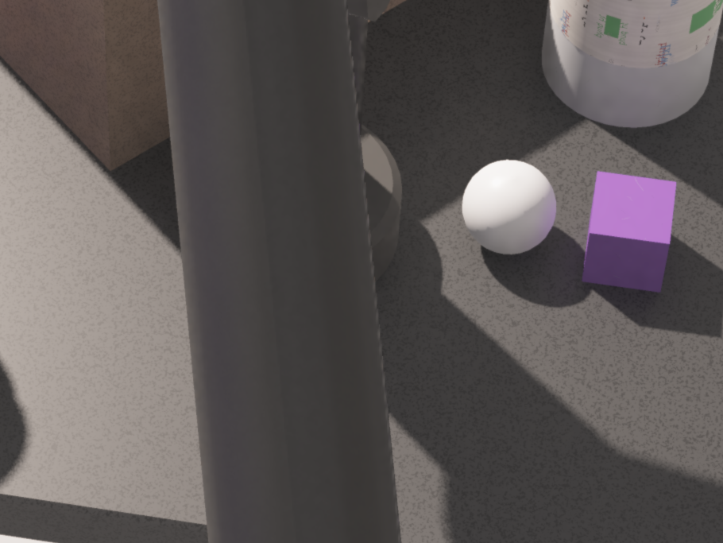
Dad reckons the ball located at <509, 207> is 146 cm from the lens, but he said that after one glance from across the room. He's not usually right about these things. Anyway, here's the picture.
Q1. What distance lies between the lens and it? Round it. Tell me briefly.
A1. It's about 130 cm away.

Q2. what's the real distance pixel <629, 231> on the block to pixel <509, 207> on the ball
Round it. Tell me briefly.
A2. About 5 cm, straight-line.

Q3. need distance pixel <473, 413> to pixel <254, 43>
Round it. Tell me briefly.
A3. approx 45 cm

